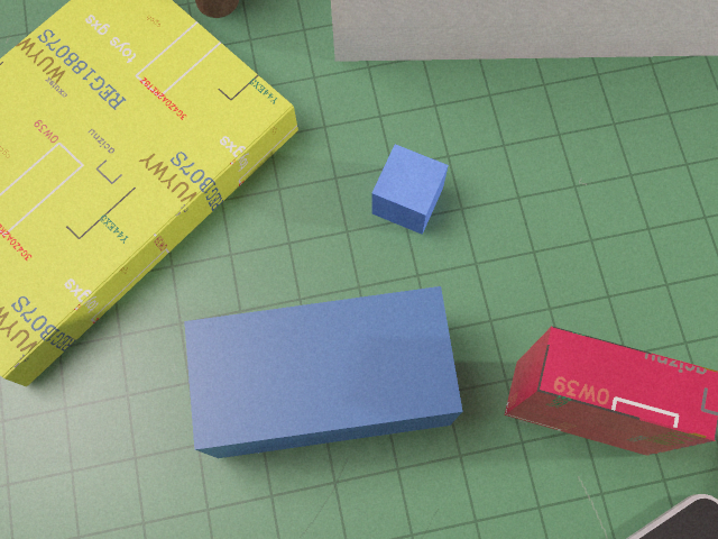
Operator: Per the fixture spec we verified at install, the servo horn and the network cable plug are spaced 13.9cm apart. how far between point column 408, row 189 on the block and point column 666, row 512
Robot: 20cm
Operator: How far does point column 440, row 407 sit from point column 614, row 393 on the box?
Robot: 7.3cm
